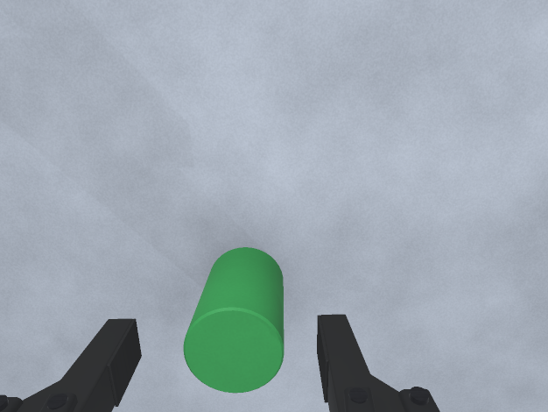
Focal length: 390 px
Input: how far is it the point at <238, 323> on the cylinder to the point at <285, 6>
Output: The distance is about 11.1 cm.
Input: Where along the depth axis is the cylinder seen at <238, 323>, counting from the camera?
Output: The depth is 12.2 cm.
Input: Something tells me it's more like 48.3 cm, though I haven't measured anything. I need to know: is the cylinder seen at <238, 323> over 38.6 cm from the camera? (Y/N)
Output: N
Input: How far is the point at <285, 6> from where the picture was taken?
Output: Close to 14 cm.
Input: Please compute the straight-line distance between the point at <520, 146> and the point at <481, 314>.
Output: approx 7.5 cm
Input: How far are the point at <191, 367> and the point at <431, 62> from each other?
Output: They're about 13.7 cm apart.
